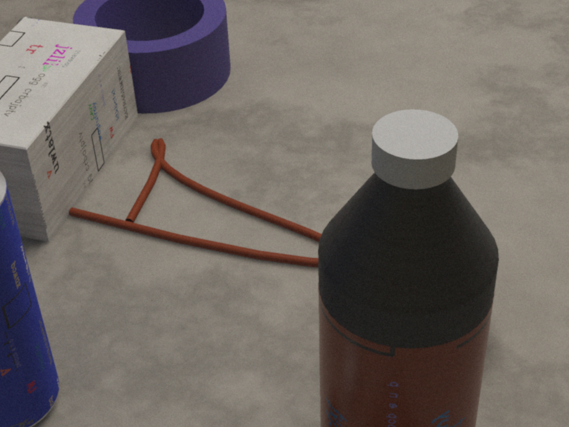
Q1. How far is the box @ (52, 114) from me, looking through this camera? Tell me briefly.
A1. Looks like 22.3 inches.

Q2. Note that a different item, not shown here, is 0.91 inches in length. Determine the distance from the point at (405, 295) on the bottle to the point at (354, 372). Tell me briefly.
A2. roughly 1.9 inches

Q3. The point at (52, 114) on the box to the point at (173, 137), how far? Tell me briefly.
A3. ~4.5 inches

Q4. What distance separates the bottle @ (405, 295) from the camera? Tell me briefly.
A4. About 14.1 inches from the camera.

